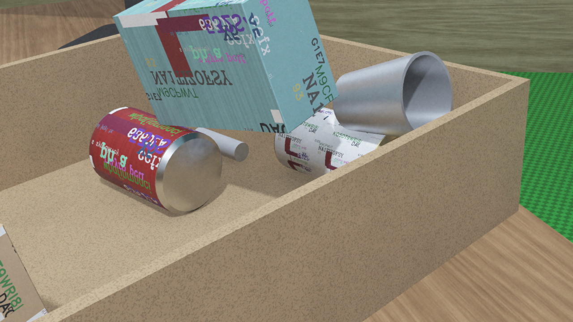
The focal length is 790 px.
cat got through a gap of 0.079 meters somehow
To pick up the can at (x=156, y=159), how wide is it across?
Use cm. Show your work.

Distance from the camera ~ 68.9 cm
Opposite edges: (140, 196), (168, 125)
Size in pixels = sqrt((168 - 140)**2 + (196 - 125)**2) = 76 px
Real size = distance from the camera * size in pixels / focal length = 68.9 * 76 / 790 = 6.6 cm
